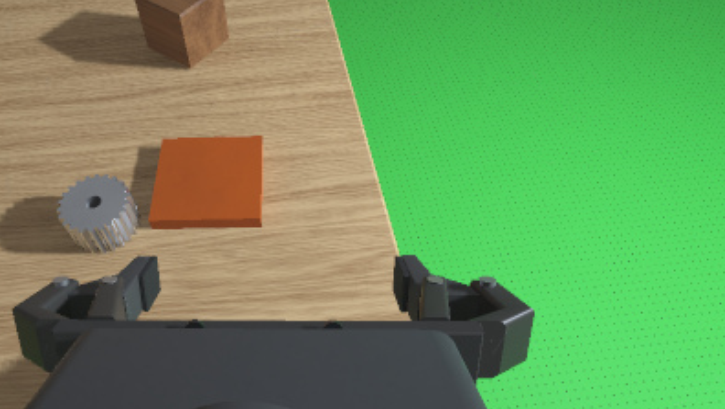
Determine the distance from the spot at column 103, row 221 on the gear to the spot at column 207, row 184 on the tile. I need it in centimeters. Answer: 5.9 cm
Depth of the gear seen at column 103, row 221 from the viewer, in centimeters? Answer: 23.1 cm
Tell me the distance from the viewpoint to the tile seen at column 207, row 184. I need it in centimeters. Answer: 26.7 cm
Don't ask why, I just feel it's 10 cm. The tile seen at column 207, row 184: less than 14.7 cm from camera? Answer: No
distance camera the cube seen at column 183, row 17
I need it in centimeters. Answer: 30.5 cm
